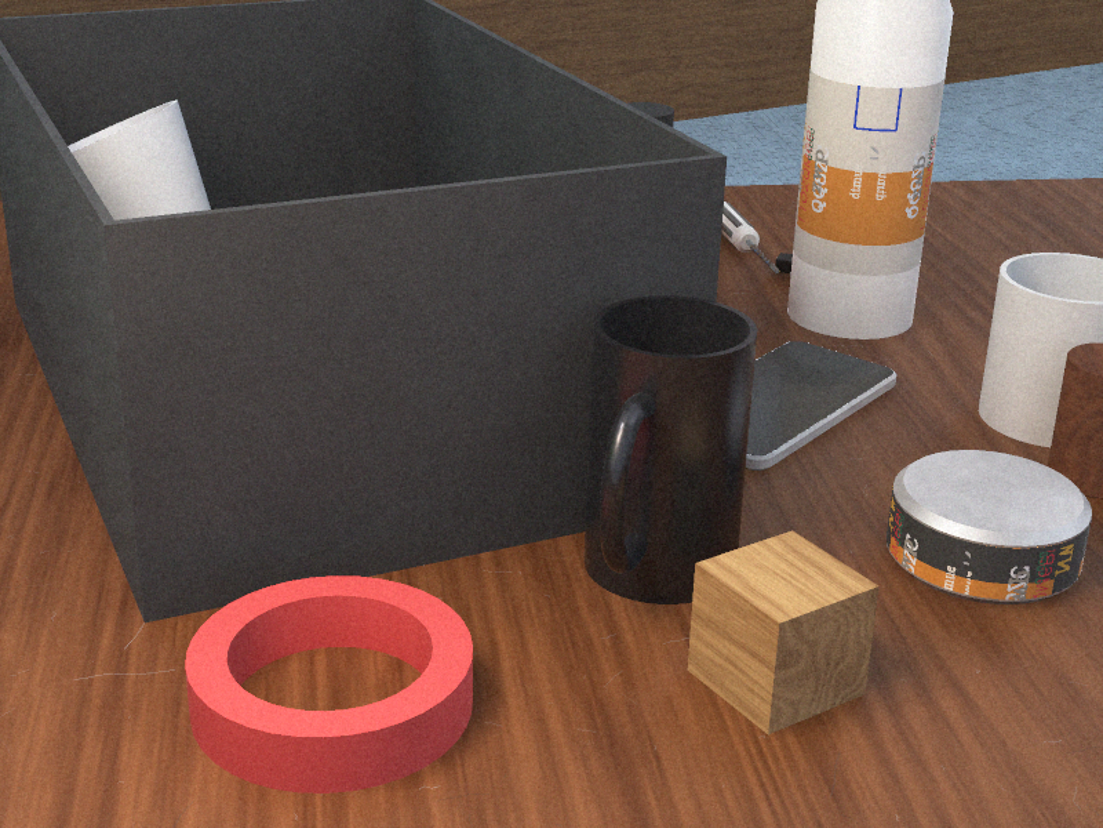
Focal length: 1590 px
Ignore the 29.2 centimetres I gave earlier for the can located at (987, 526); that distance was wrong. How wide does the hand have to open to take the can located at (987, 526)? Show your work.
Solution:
Distance from the camera ≈ 68.4 cm
Opposite edges: (890, 509), (1085, 544)
Size in pixels = sqrt((1085 - 890)^2 + (544 - 509)^2) = 198 px
True size = distance from the camera * size in pixels / focal length = 68.4 * 198 / 1590 = 8.5 cm
